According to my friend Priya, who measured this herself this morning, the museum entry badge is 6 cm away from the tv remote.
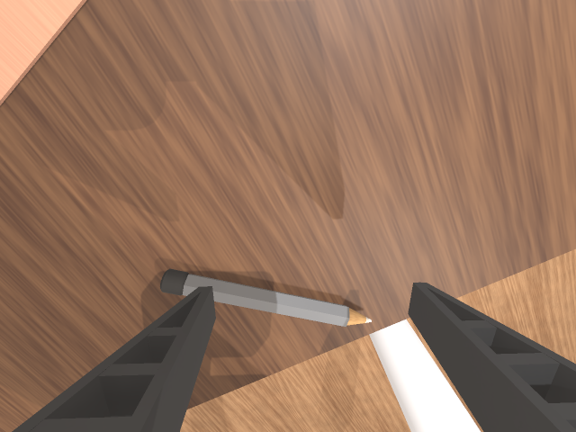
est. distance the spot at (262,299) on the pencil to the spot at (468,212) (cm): 10
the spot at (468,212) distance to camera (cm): 11
